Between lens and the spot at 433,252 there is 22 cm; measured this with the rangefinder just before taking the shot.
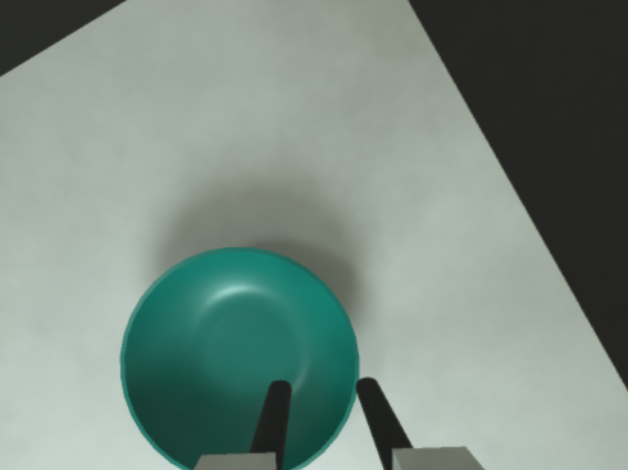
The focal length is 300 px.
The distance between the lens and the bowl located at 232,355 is 21 cm.
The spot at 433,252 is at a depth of 22 cm.
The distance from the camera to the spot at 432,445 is 21 cm.
